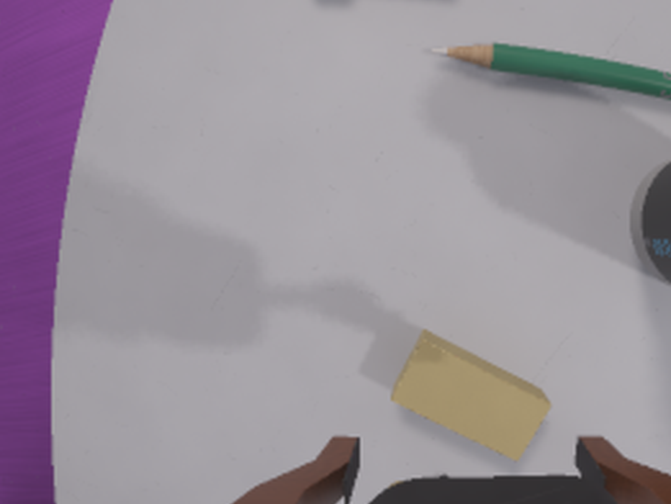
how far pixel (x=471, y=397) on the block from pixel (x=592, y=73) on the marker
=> around 147 mm
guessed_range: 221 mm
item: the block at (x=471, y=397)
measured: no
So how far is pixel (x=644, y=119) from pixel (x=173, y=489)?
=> around 297 mm
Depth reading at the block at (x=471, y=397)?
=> around 208 mm
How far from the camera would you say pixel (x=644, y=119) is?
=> around 212 mm
